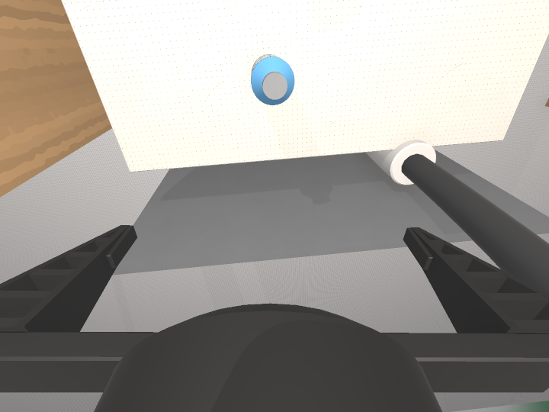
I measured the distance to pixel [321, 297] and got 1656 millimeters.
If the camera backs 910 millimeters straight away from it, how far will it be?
2566 millimeters

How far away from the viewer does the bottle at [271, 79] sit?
261 millimeters

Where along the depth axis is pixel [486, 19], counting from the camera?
338 millimeters

